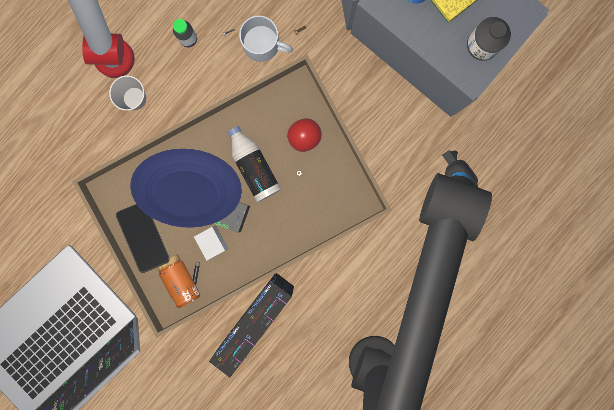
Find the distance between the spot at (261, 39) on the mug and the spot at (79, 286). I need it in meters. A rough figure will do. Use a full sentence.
A string stretched from the spot at (261, 39) on the mug to the spot at (79, 286) would measure 0.7 m.

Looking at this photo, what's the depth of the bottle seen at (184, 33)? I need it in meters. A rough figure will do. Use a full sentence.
The distance from the camera to the bottle seen at (184, 33) is 1.9 m.

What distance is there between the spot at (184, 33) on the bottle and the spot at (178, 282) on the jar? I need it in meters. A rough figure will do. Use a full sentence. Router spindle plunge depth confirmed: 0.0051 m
The Euclidean distance from the spot at (184, 33) on the bottle to the spot at (178, 282) on the jar measures 0.6 m.

